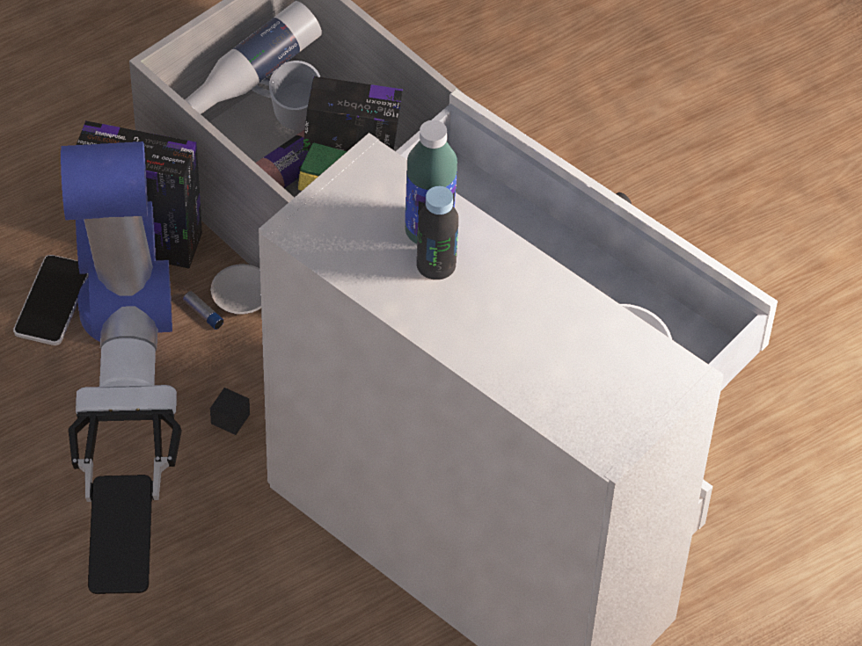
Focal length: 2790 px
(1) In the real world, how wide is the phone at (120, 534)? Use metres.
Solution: 0.07 metres
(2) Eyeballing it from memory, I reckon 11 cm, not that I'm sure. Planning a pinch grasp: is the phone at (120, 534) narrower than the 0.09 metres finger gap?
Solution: yep
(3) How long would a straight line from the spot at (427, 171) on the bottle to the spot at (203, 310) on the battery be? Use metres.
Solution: 0.77 metres
